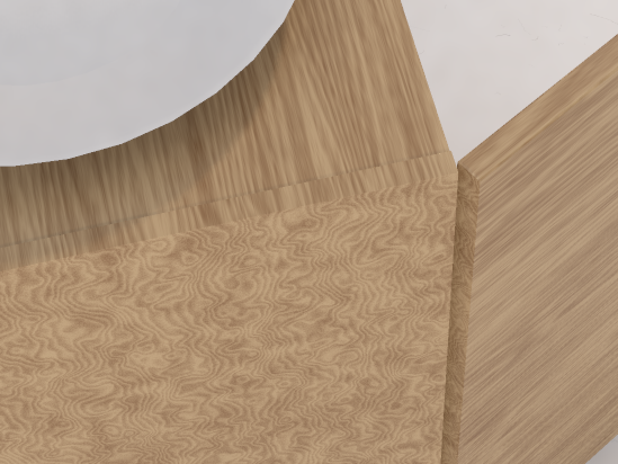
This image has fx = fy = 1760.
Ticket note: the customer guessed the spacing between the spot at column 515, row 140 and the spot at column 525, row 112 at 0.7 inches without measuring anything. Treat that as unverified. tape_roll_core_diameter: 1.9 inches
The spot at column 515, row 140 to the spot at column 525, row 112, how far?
0.6 inches.
